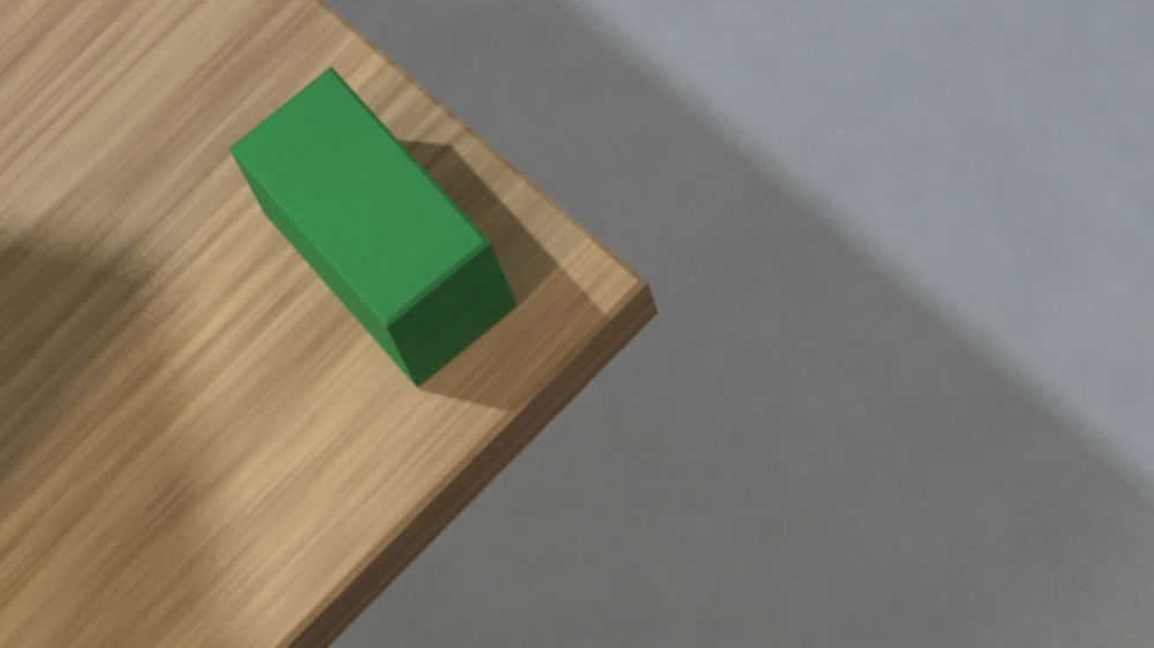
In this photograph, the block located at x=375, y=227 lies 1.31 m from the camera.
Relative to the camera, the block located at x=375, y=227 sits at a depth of 1.31 m.
